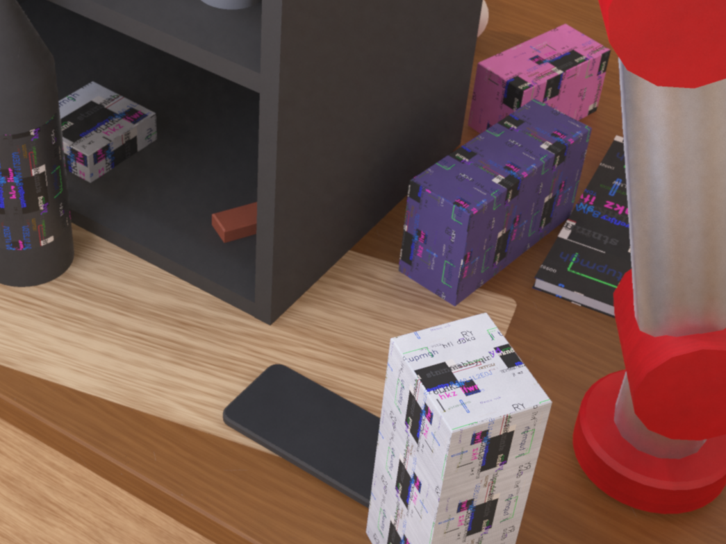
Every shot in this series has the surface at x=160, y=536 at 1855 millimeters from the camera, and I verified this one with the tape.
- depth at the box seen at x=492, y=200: 943 millimeters.
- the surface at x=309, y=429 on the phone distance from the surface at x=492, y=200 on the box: 223 millimeters.
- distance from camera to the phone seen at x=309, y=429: 874 millimeters.
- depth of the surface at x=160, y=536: 1855 millimeters.
